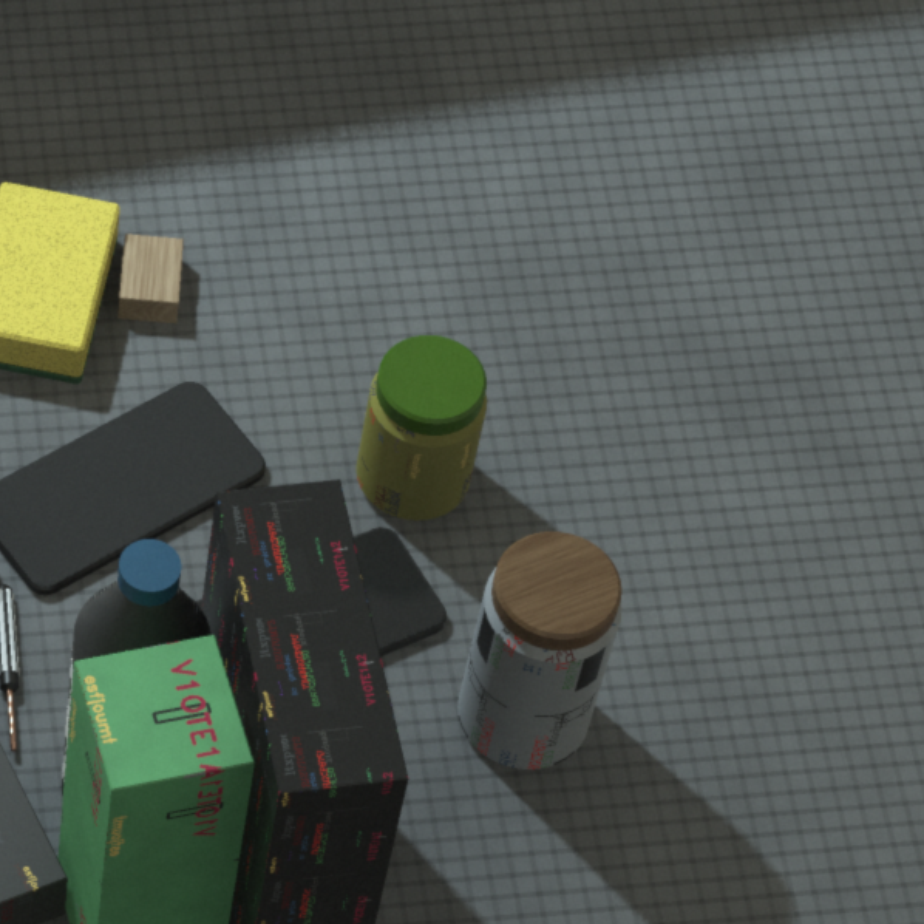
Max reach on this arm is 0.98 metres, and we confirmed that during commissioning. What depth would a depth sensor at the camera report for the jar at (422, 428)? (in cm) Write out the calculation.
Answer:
True size ~ 6.1 cm
Edges: (367, 415), (479, 440)
Size in pixels = sqrt((479 - 367)**2 + (440 - 415)**2) = 115 px
Focal length ~ 3930 px
Depth = focal length * true size / size in pixels = 3930 * 6.1 / 115 = 208.5 cm
